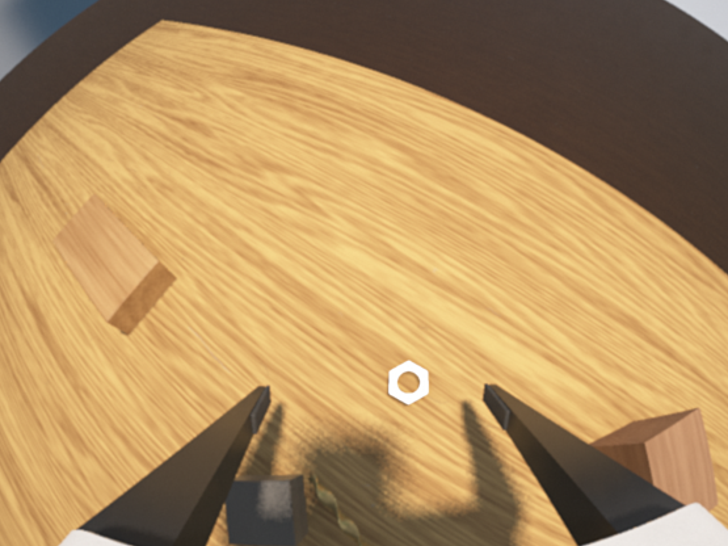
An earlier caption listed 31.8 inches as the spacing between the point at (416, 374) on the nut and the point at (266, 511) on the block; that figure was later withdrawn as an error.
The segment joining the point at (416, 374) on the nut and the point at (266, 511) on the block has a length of 4 inches.
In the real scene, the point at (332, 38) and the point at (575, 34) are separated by 54.3 inches, point to point.
